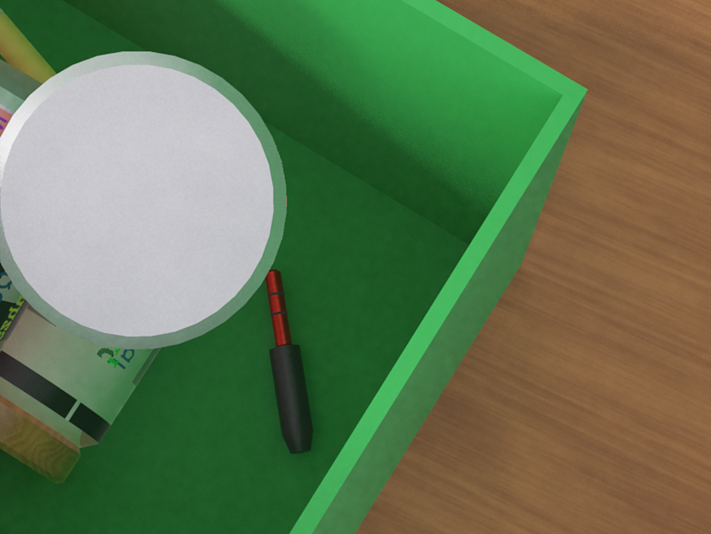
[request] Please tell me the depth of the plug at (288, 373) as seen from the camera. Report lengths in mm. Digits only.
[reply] 705
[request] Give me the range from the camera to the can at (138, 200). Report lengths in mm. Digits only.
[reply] 540
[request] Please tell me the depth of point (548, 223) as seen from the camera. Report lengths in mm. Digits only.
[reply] 732
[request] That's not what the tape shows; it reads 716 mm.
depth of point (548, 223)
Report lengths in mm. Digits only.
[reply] 716
